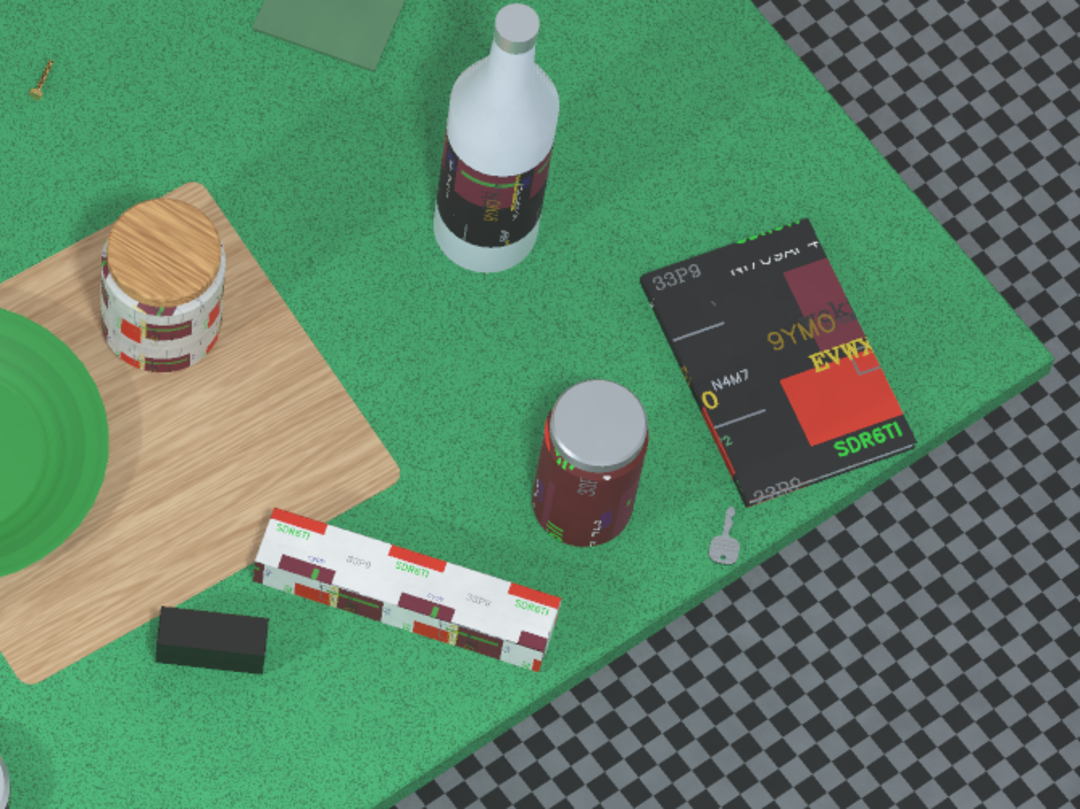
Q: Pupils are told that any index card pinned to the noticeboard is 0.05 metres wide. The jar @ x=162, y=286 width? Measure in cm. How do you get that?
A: Distance ≈ 395.7 cm
Opposite edges: (102, 283), (223, 287)
Span in pixels = sqrt((223 - 102)^2 + (287 - 283)^2) = 121 px
Focal length ≈ 5630 px
True span = distance * span in pixels / focal length = 395.7 * 121 / 5630 = 8.5 cm
